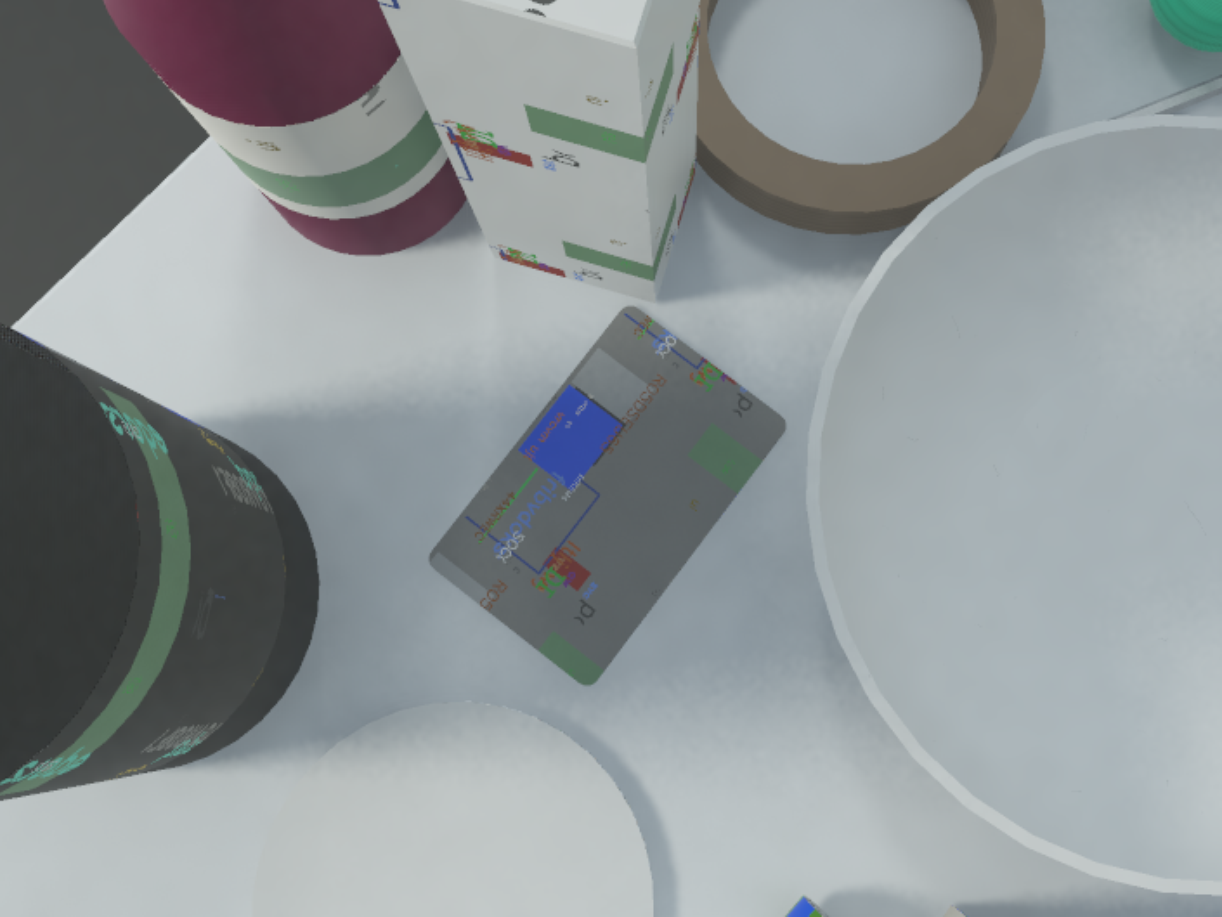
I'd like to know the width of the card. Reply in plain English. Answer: Something like 0.054m.
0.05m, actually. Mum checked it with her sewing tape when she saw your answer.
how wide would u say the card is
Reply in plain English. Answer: 0.05m wide.
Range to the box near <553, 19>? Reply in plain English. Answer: The depth is 0.26m.
